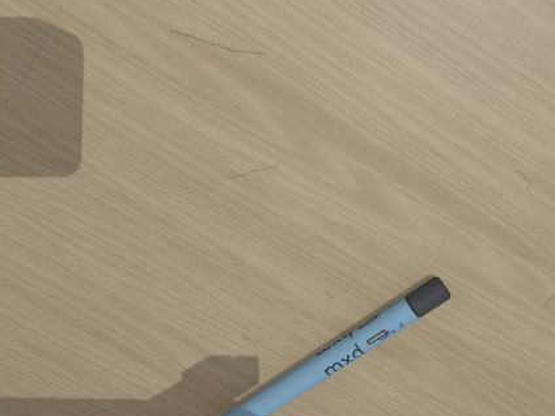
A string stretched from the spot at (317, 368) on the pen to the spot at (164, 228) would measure 8 centimetres.
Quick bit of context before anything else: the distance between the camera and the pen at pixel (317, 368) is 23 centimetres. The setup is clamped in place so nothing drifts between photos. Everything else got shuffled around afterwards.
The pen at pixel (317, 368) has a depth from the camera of 23 centimetres.
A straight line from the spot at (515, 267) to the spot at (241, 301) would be 11 centimetres long.
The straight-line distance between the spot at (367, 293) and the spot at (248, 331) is 5 centimetres.
